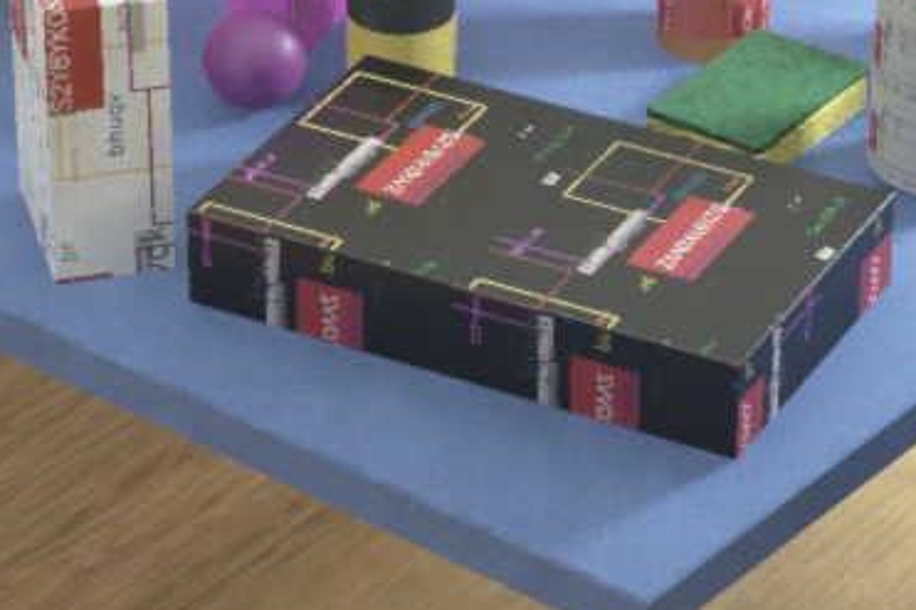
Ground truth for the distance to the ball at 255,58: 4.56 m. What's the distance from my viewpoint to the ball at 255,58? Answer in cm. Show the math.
Distance ≈ 456.0 cm (given)
Answer: 456.0 cm
